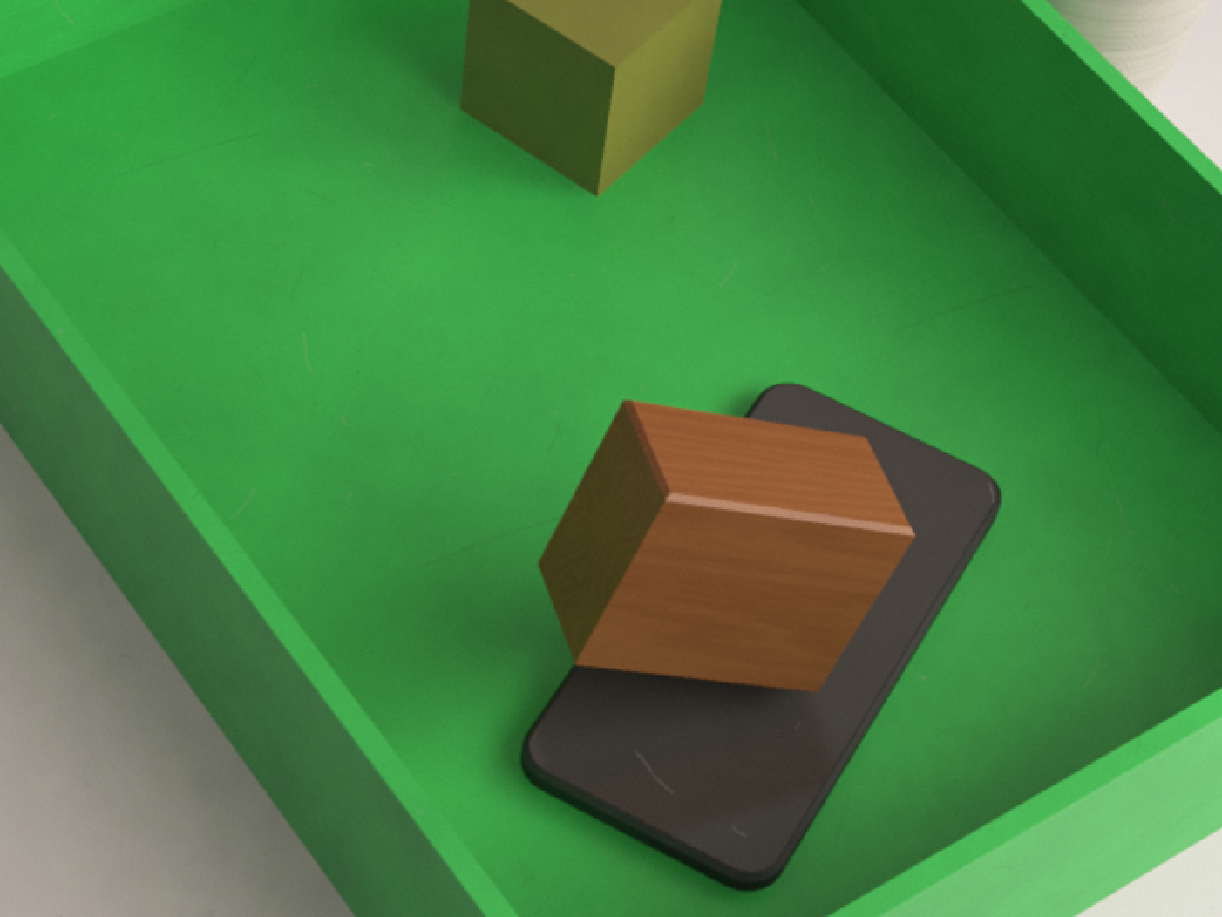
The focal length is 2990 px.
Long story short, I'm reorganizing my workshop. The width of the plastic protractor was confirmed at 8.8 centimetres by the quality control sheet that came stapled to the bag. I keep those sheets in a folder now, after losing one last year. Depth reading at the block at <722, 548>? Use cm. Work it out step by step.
Real size ≈ 8.4 cm
Edges: (558, 525), (888, 577)
Size in pixels = √((888 - 558)² + (577 - 525)²) = 334 px
Distance from the camera = focal length · real size / size in pixels = 2990 · 8.4 / 334 = 75.2 cm
